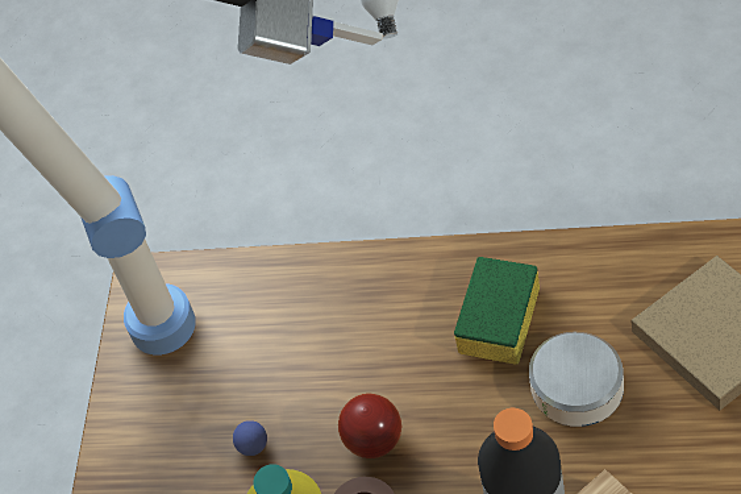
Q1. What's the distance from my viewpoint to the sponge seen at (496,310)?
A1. Roughly 1.38 m from the viewpoint.

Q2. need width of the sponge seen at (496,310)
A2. About 0.07 m across.

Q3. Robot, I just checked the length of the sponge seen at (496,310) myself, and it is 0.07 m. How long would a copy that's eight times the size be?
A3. Going by the figure you gave, it's 0.56 m.

